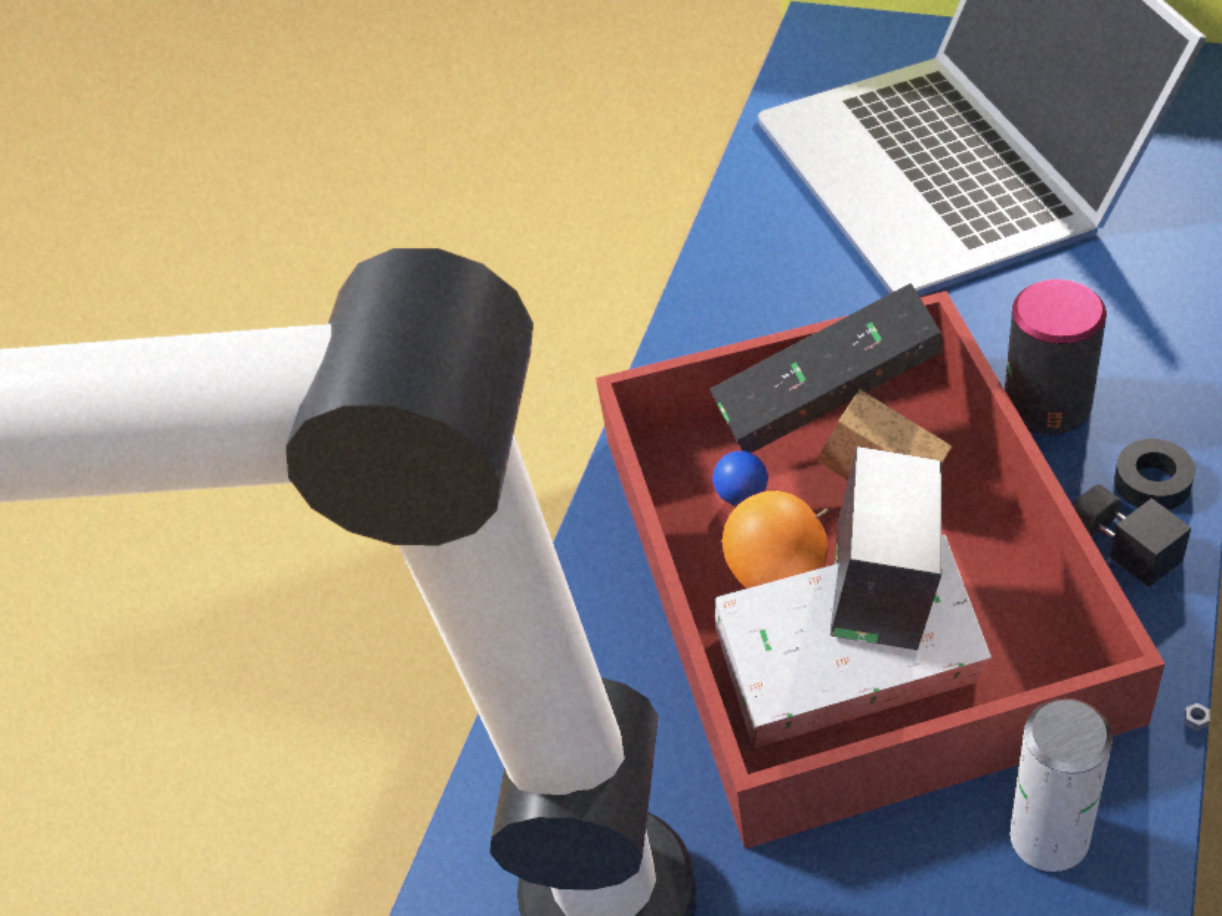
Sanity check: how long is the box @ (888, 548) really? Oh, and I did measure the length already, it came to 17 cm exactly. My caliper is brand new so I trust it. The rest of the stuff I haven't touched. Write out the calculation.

Actual span = 17.0 cm, as given
Answer: 17.0 cm
